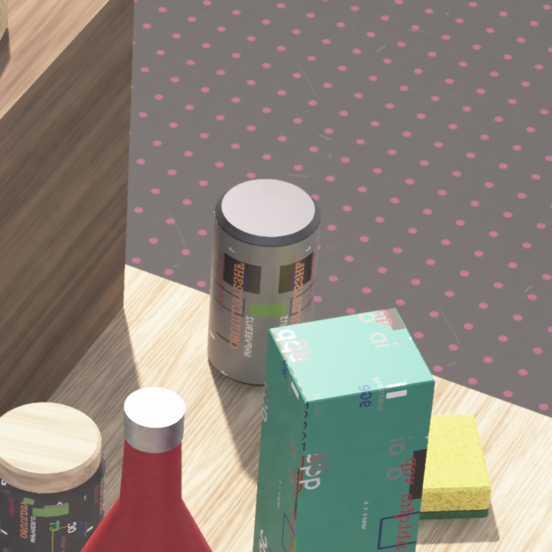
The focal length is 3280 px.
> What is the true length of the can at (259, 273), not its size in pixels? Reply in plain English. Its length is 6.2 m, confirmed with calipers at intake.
Roughly 0.13 m. The 6.2 m figure must have the wrong number or unit.
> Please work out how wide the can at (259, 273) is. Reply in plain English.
Roughly 0.07 m.
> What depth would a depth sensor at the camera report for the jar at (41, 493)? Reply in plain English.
Looks like 1.82 m.
